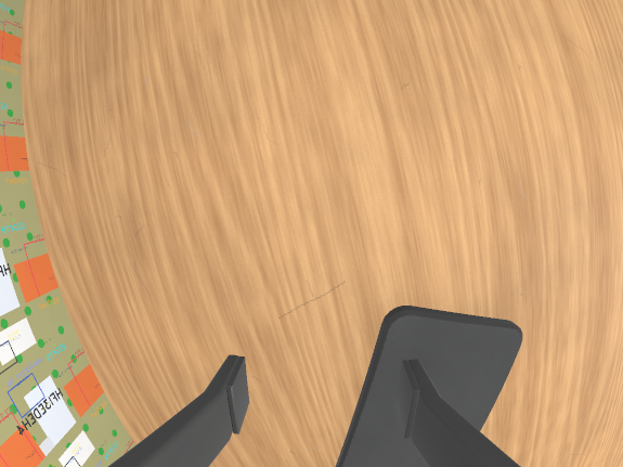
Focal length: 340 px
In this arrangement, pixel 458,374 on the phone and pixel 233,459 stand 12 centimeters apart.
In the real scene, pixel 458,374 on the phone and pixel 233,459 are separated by 12 centimeters, point to point.
